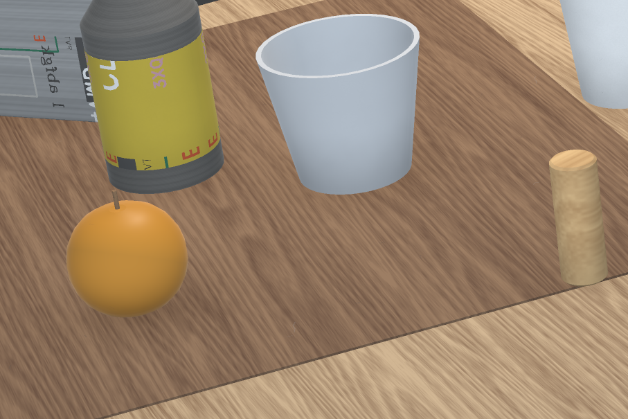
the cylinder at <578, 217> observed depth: 124.4 cm
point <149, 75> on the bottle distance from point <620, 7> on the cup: 26.7 cm
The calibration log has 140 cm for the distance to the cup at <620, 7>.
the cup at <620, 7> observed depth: 140 cm
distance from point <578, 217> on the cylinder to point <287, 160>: 25.2 cm
